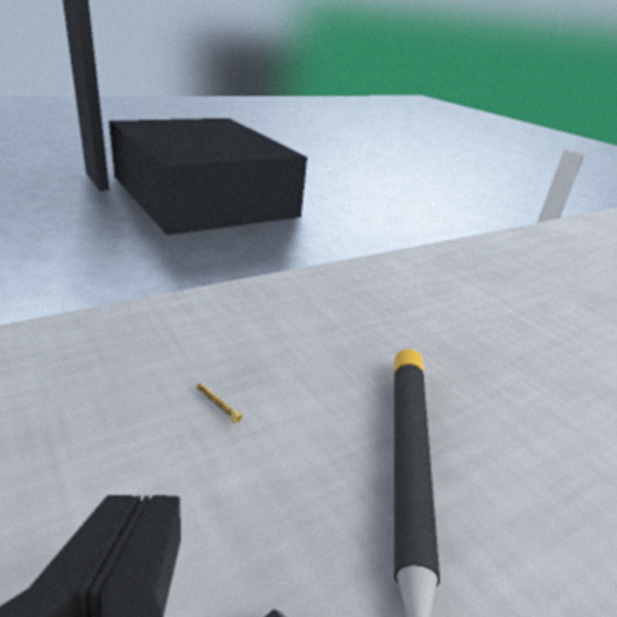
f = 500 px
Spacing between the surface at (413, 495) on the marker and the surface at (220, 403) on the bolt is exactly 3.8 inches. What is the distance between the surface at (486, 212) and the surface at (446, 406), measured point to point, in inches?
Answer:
114.7 inches
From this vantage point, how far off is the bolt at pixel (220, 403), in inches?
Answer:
9.2 inches
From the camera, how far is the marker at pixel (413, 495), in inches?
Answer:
7.3 inches
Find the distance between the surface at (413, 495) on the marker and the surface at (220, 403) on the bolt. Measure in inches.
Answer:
3.8 inches
